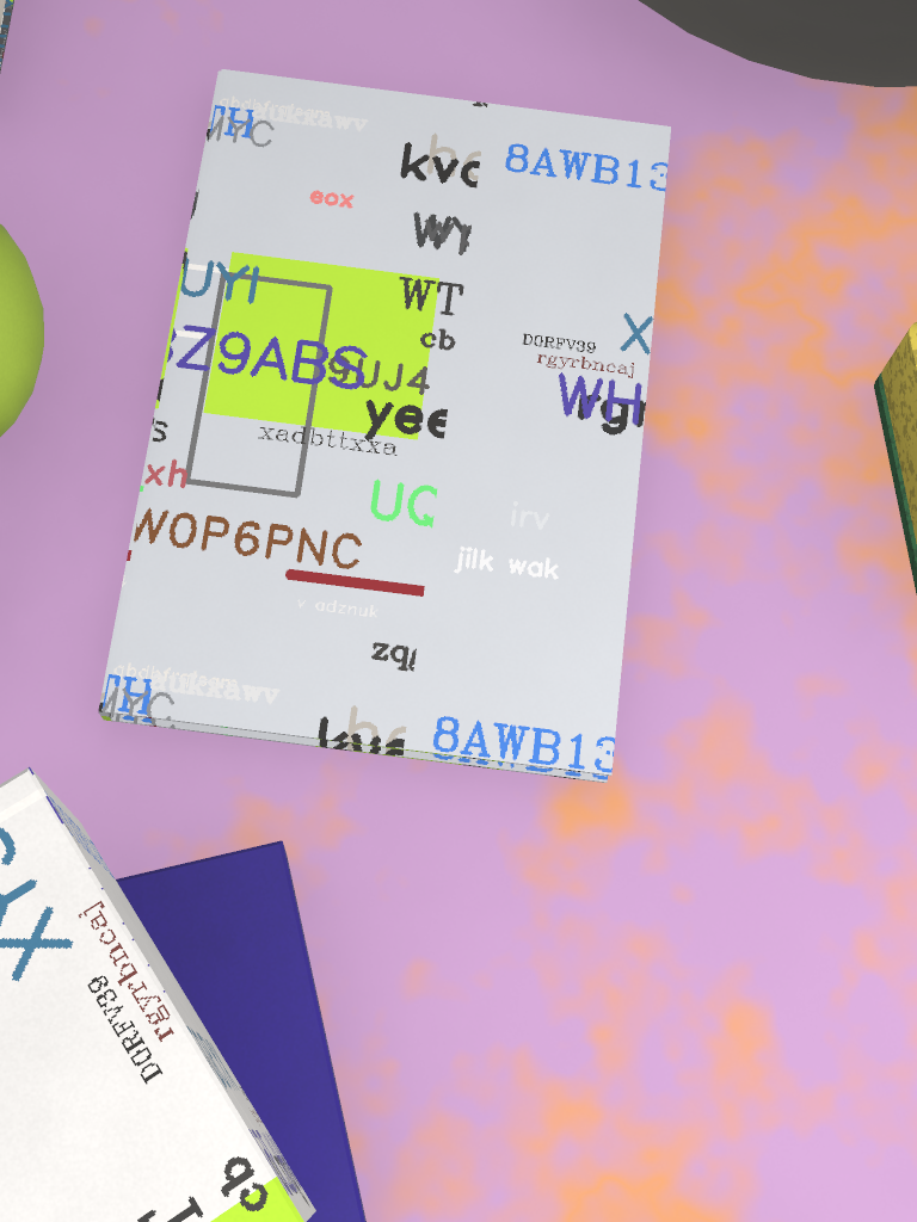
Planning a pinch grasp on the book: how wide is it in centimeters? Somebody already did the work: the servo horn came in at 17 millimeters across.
11.8
